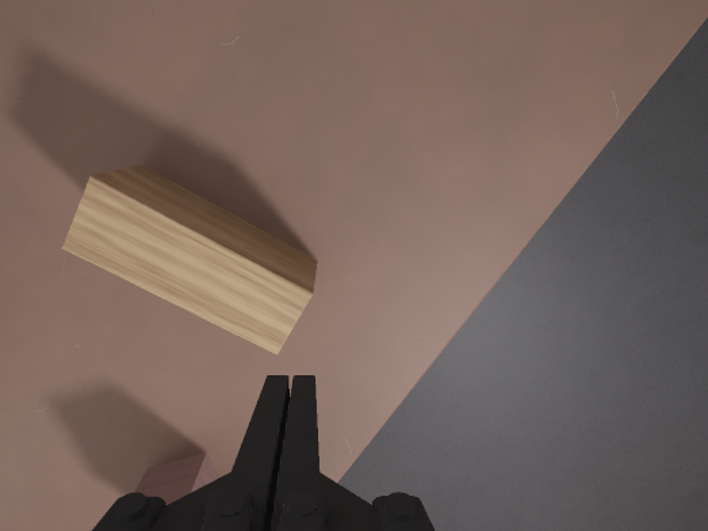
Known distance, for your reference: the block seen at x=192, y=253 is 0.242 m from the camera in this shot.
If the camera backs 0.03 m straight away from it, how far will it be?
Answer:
0.272 m
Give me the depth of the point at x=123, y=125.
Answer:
0.283 m
